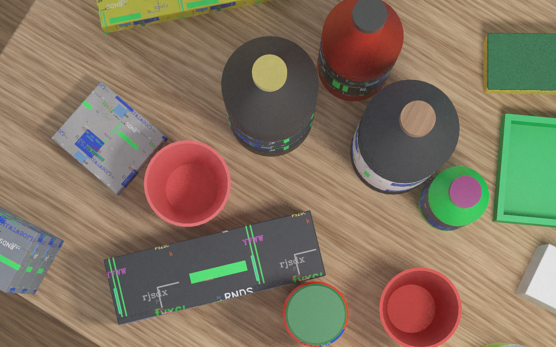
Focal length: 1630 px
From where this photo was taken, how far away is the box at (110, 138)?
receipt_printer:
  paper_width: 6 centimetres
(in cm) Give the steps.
Real size ≈ 9.1 cm
Opposite edges: (76, 109), (143, 167)
Apparent size = √((143 − 76)² + (167 − 109)²) = 89 px
Distance = focal length × real size / apparent size = 1630 × 9.1 / 89 = 166.7 cm
